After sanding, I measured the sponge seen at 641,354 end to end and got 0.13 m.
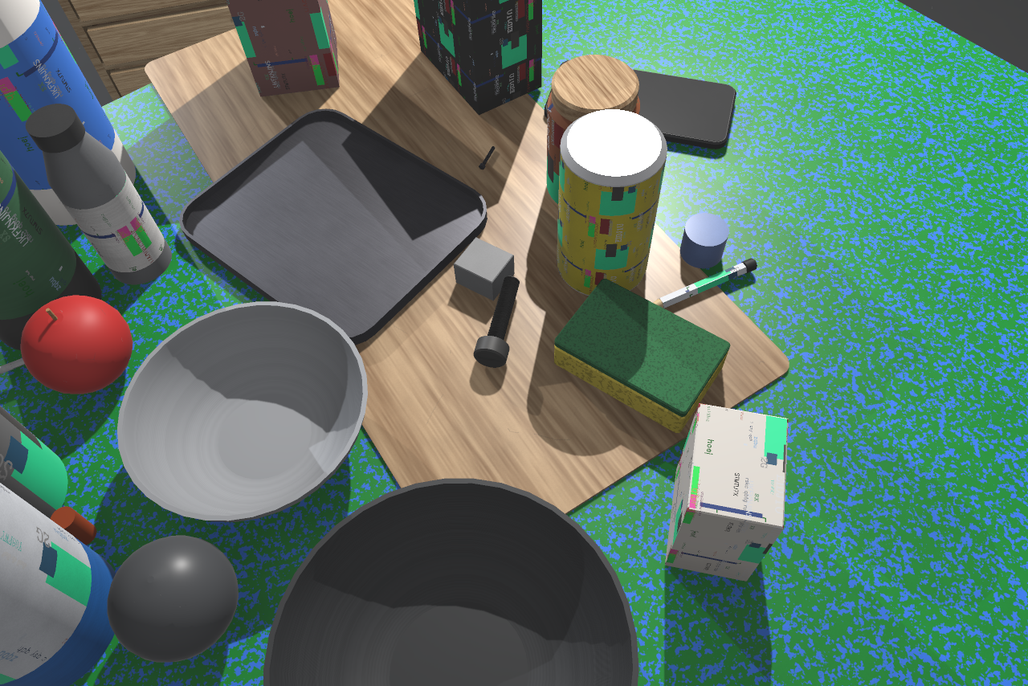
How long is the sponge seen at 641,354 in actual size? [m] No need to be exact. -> 0.13 m
